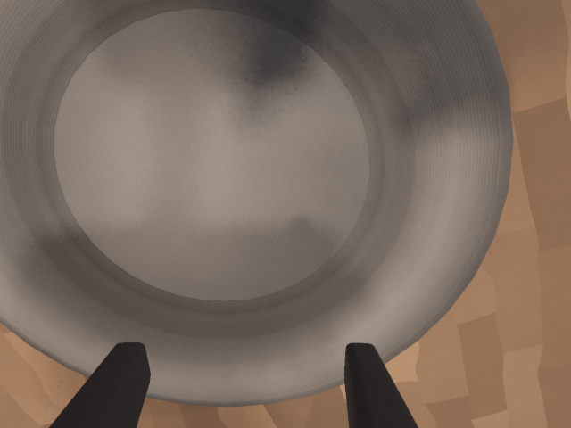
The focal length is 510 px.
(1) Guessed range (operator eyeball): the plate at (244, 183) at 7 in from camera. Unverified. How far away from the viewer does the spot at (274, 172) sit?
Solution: Approximately 6 in.
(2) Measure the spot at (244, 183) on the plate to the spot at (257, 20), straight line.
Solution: 2 in
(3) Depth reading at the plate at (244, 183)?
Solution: The camera is 6 in from the plate at (244, 183).
